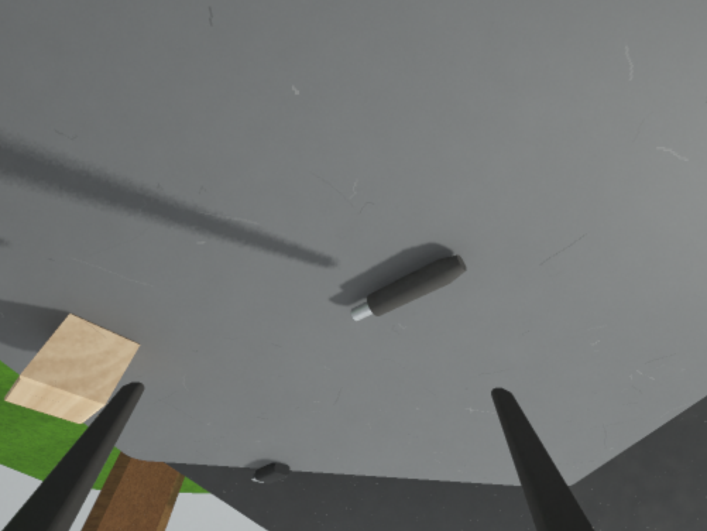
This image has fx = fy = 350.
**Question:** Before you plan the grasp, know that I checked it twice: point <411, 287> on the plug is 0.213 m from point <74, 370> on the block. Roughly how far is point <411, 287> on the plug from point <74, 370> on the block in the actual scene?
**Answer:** 0.213 m

